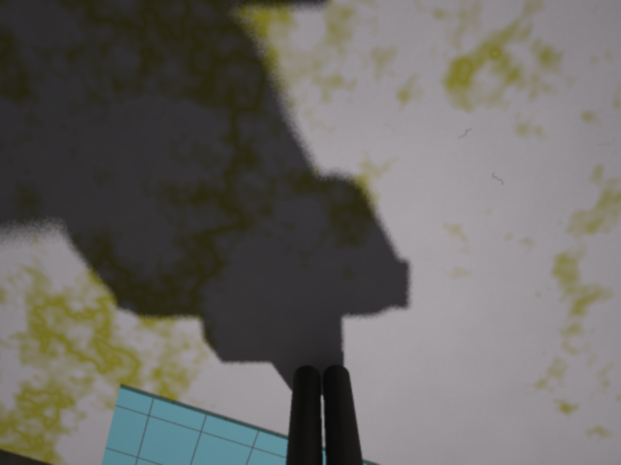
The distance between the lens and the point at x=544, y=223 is 10.6 cm.
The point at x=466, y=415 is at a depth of 12.3 cm.
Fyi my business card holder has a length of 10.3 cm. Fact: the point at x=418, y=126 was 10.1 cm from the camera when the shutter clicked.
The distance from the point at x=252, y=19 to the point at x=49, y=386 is 14 cm.
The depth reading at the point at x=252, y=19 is 9.6 cm.
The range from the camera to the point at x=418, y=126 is 10.1 cm.
